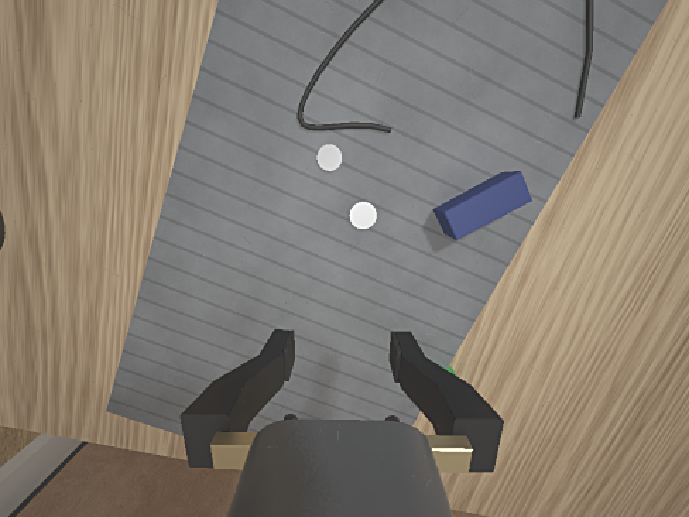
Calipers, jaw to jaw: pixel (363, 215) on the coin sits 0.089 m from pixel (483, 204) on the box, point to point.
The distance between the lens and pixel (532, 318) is 0.255 m.
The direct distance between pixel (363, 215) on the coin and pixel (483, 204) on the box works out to 0.089 m.
